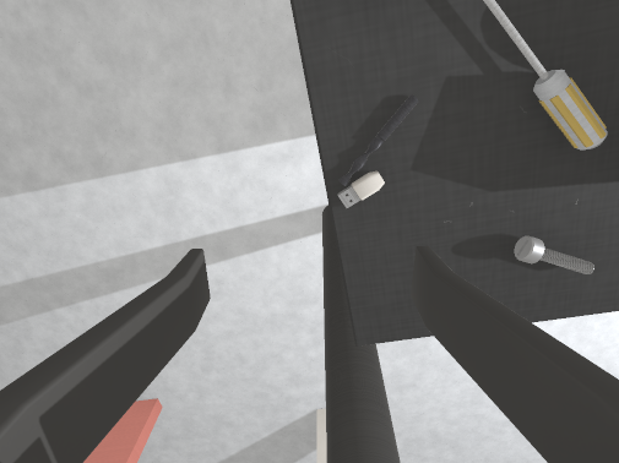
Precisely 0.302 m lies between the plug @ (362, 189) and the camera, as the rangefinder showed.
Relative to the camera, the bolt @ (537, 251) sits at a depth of 0.308 m.
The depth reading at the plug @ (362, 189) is 0.302 m.
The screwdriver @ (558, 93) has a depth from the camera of 0.255 m.
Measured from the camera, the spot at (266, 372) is 1.834 m away.
